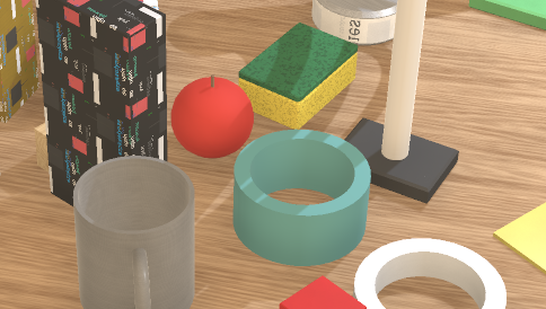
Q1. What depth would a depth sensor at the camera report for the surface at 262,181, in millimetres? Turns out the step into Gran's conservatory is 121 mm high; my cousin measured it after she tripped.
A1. 1102 mm

